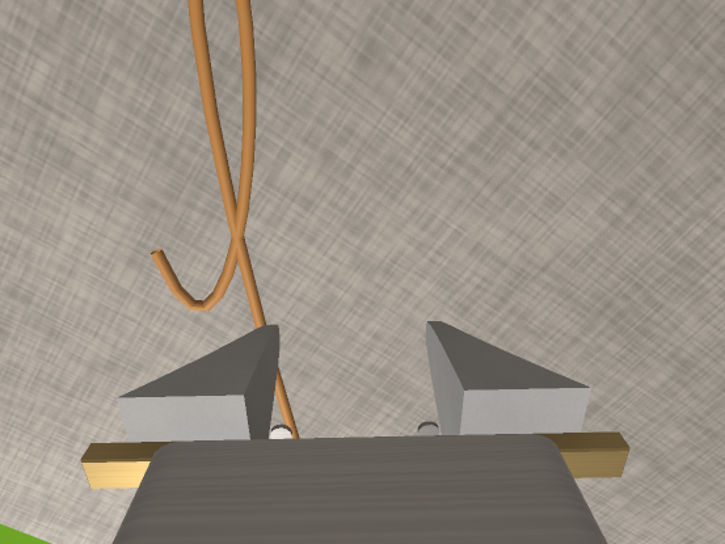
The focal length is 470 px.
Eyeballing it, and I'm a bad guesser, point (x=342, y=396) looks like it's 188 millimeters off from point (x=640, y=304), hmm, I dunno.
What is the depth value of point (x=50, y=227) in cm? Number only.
20.3
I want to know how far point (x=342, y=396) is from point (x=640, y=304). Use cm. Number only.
15.3
